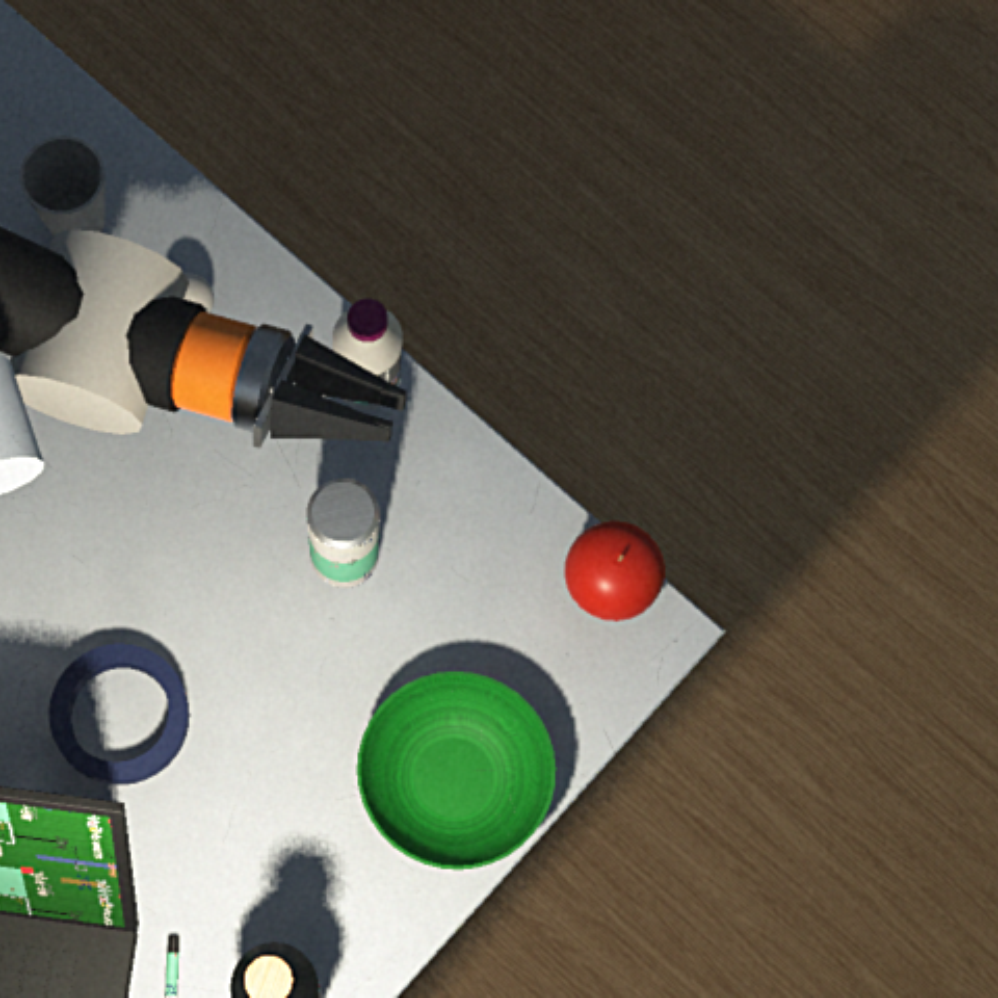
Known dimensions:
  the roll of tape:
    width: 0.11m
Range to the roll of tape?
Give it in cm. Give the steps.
True size = 11.0 cm (from the question)
Opposite edges: (70, 665), (169, 763)
Size in pixels = √((169 - 70)² + (763 - 665)²) = 139 px
Focal length ≈ 2180 px
Distance from the camera = focal length · true size / size in pixels = 2180 · 11.0 / 139 = 172.5 cm
